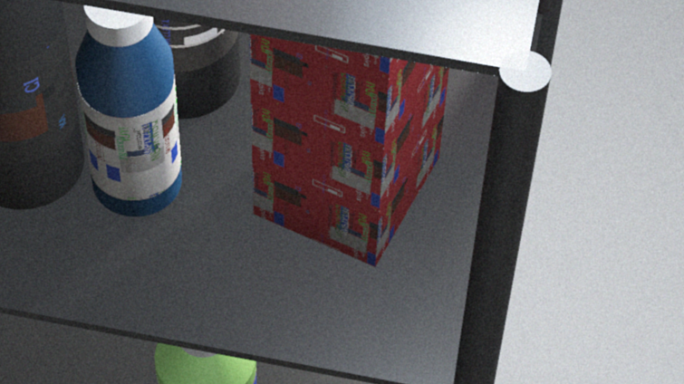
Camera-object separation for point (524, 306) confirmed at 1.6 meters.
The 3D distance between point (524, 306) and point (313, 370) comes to 0.649 meters.
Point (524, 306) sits 1.6 meters from the camera.
